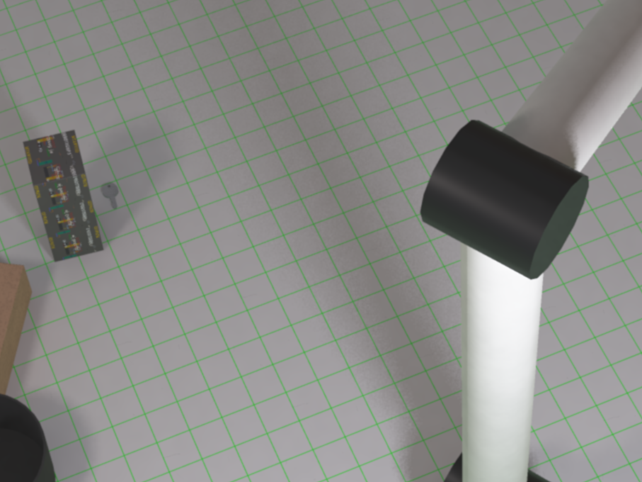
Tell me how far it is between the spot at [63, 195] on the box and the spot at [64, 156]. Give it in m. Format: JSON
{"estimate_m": 0.05}
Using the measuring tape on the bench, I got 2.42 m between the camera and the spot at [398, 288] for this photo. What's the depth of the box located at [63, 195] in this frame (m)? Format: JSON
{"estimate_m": 2.33}
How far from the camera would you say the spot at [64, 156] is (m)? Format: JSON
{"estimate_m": 2.32}
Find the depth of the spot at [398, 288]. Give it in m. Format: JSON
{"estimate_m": 2.42}
